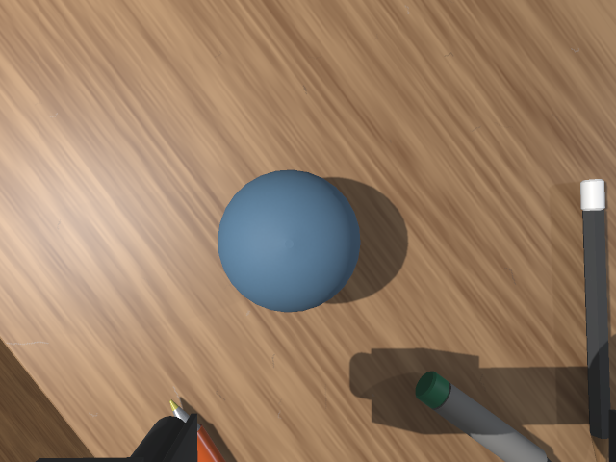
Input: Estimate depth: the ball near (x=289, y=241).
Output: 0.148 m.
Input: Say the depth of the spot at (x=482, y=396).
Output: 0.21 m.
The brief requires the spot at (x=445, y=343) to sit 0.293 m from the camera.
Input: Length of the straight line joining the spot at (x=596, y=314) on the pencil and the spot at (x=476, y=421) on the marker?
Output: 0.075 m.
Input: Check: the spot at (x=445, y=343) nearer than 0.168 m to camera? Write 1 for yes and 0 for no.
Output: 0
